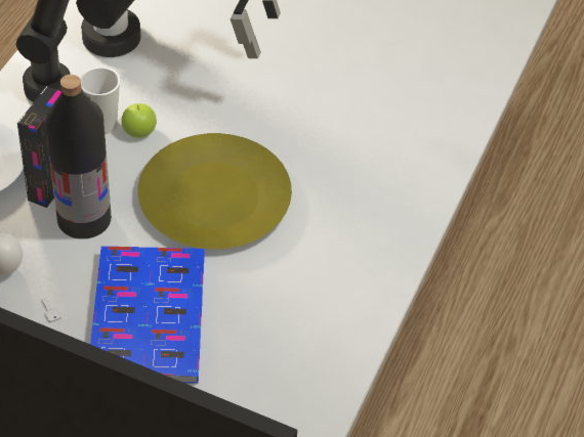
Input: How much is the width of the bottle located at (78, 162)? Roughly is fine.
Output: 8 cm
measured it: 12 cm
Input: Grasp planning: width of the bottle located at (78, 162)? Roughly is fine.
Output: 12 cm
